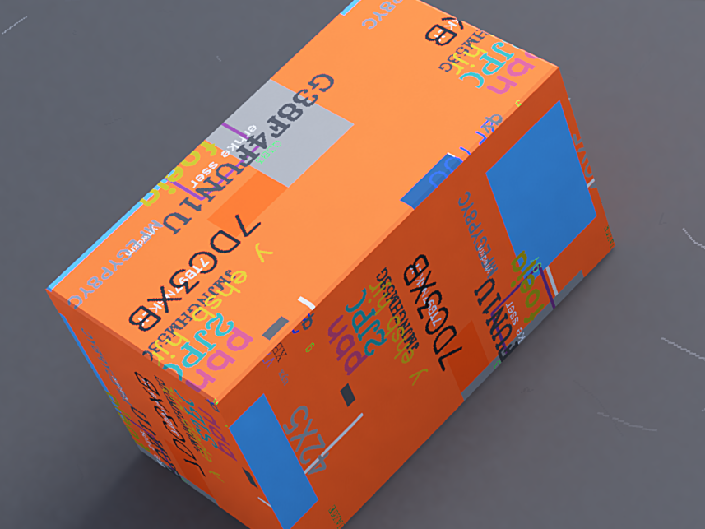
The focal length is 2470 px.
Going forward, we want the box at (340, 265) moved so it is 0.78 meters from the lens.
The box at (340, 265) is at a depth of 0.6 meters.
